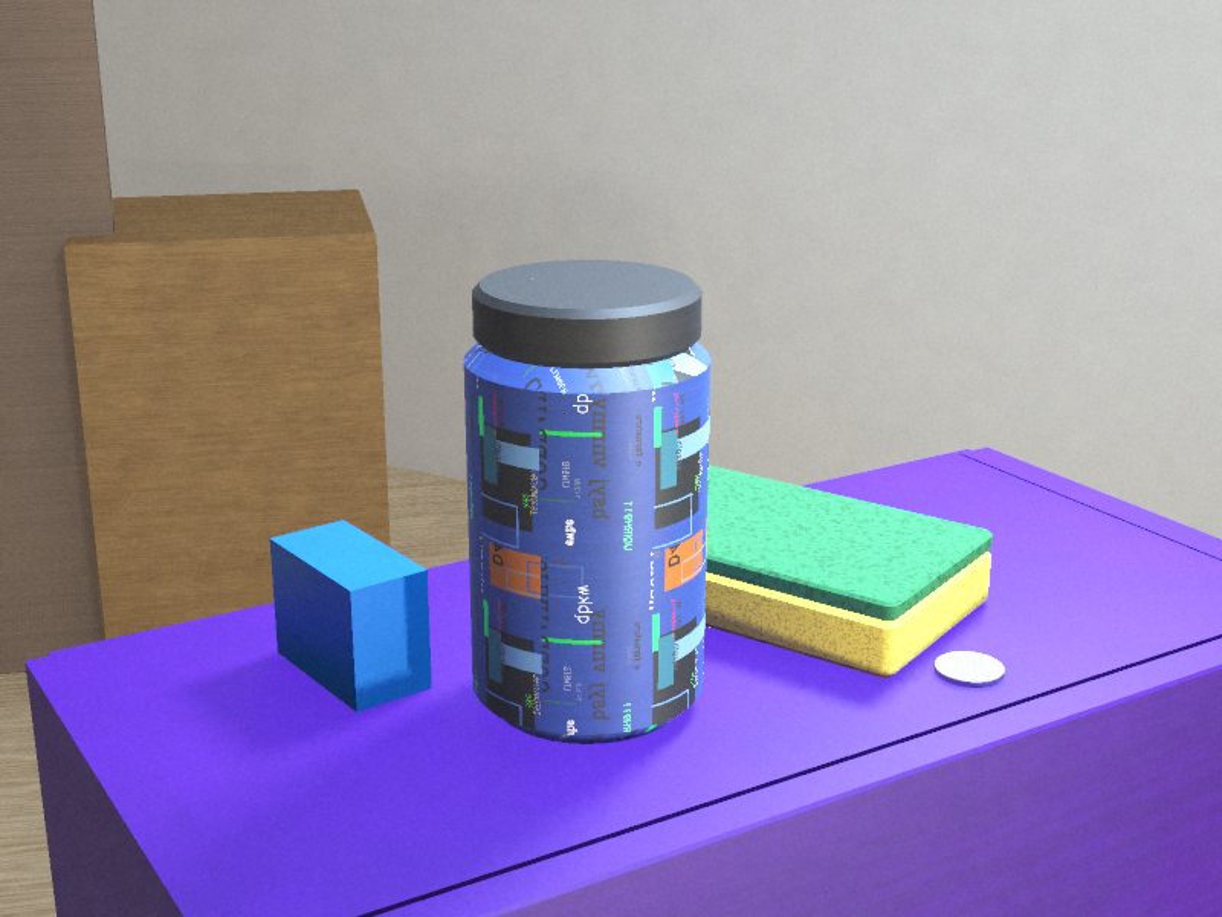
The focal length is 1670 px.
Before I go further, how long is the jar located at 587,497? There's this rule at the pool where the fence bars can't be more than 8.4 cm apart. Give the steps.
Distance from the camera: about 44.4 cm
Edge pixels: (587, 260), (587, 743)
Apparent size = 743 - 260 = 483 px
True size = distance from the camera * apparent size / focal length = 44.4 * 483 / 1670 = 12.8 cm
